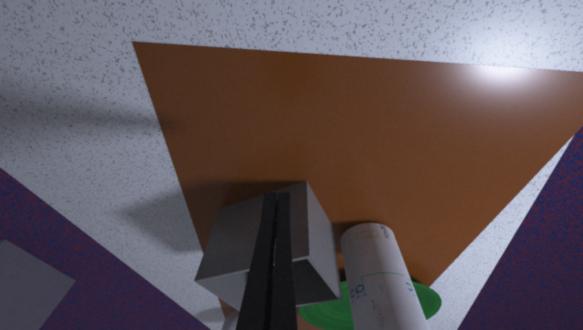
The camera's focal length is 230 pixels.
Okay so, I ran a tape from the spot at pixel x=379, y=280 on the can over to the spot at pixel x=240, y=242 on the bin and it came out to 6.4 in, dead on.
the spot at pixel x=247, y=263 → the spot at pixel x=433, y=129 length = 9.2 in
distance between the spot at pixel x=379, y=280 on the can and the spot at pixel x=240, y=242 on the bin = 6.4 in
